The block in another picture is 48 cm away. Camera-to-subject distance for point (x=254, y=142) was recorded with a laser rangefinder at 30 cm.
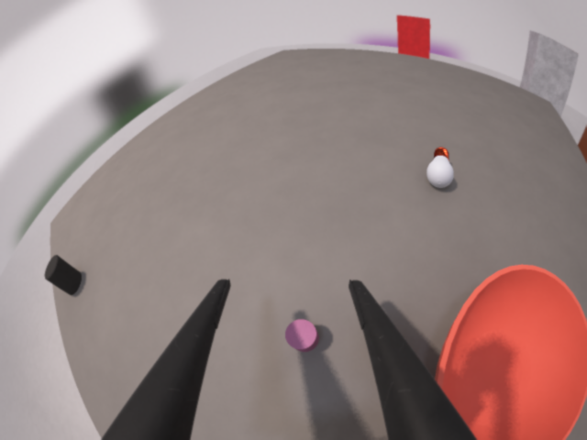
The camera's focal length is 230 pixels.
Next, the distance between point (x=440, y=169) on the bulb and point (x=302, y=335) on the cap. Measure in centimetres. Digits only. 18
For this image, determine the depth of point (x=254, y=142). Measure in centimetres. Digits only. 30
